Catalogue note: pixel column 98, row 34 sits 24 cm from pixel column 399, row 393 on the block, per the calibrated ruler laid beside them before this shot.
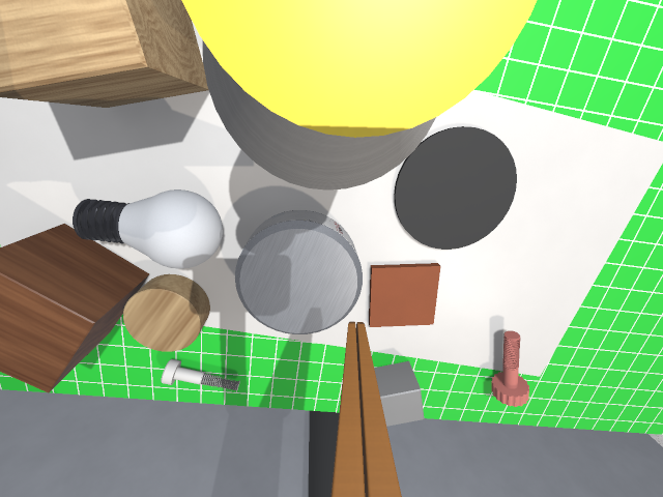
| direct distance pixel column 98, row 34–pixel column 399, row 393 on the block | 24 cm |
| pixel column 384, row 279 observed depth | 21.1 cm |
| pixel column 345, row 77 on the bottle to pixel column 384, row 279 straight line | 19.4 cm |
